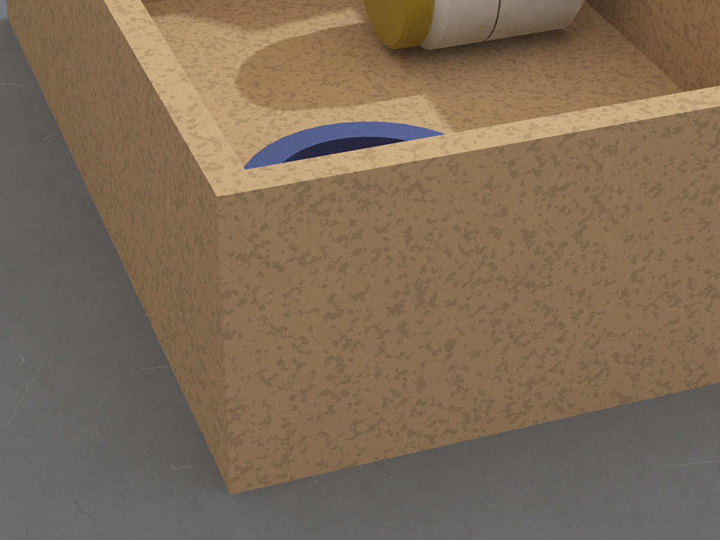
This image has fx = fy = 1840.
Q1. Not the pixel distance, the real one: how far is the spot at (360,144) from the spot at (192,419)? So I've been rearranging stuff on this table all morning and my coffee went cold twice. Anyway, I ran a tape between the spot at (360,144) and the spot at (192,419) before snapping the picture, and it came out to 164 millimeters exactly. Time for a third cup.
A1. 164 millimeters.

